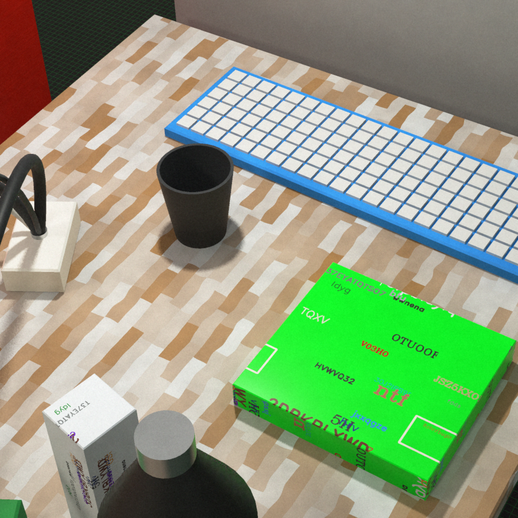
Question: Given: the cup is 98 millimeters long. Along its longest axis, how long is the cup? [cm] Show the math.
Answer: True size = 9.8 cm (as stated)
Answer: 9.8 cm
